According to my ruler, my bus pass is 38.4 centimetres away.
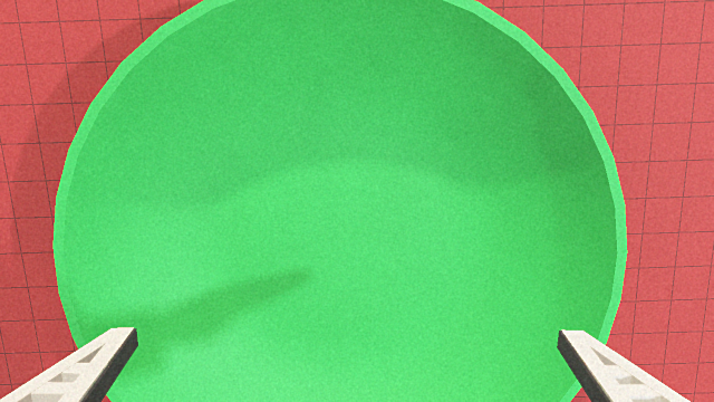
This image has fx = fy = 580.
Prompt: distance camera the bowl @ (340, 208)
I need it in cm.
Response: It's roughly 20 centimetres from the lens.

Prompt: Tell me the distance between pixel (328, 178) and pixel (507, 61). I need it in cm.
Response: That's roughly 6.9 centimetres.

